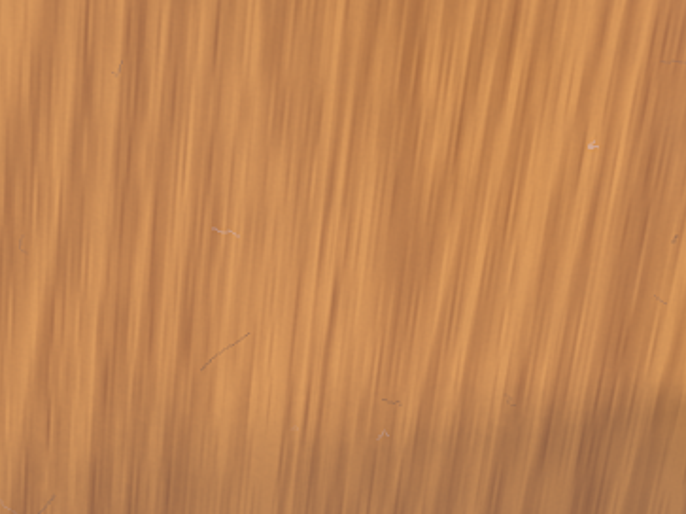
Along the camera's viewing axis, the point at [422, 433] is 0.178 m out.
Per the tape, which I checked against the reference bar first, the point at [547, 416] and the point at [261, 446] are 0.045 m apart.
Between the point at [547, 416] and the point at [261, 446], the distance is 0.045 m.
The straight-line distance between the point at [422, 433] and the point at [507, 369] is 0.017 m.
